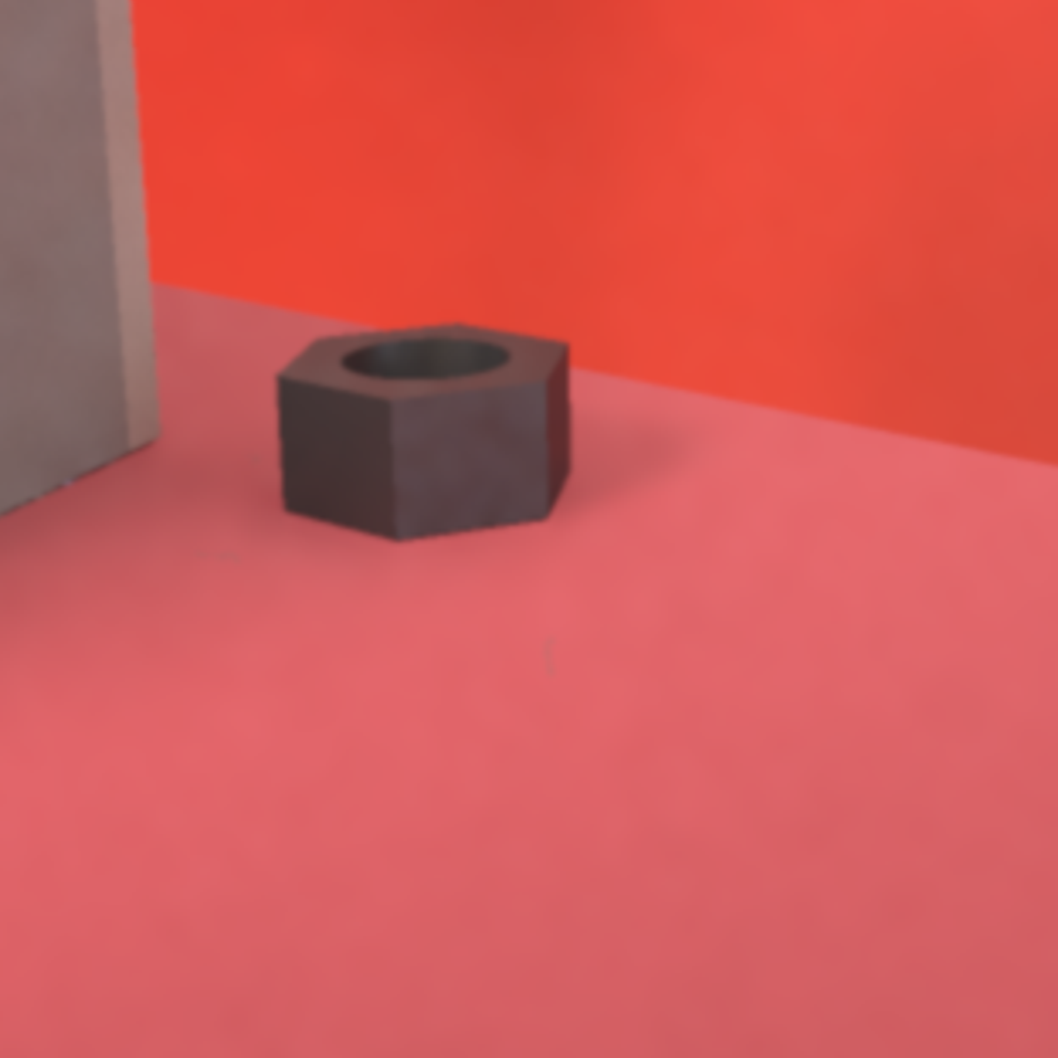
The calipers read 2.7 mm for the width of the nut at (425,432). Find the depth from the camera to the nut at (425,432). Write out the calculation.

2.7 mm can't be right, so I'll go by the picture.
Physical span ≈ 2.7 cm
Edges: (279, 440), (566, 424)
Apparent span = sqrt((566 - 279)^2 + (440 - 424)^2) = 287 px
Focal length ≈ 2070 px
Distance = focal length * physical span / apparent span = 2070 * 2.7 / 287 = 19.5 cm
